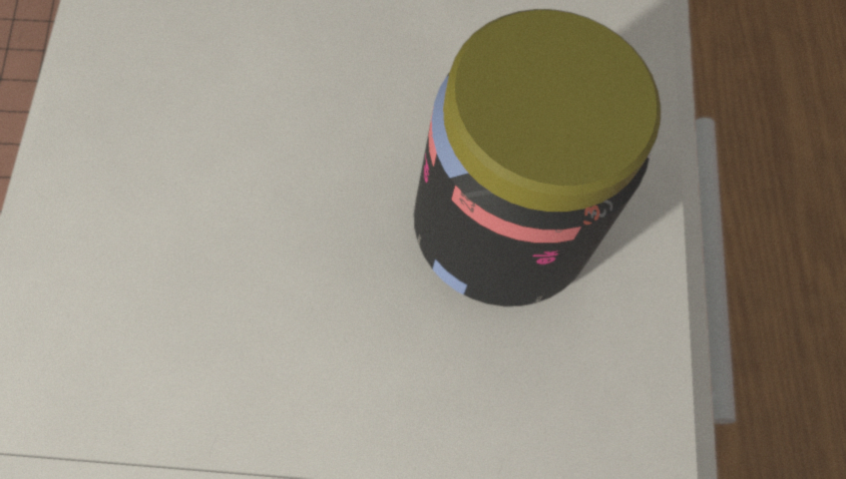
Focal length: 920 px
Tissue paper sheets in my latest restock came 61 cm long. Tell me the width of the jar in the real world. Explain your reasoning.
Distance from the camera ≈ 28.1 cm
Edge pixels: (430, 125), (634, 193)
Span in the image = √((634 − 430)² + (193 − 125)²) = 215 px
Real span = distance from the camera × span in the image ÷ focal length = 28.1 × 215 ÷ 920 = 6.6 cm
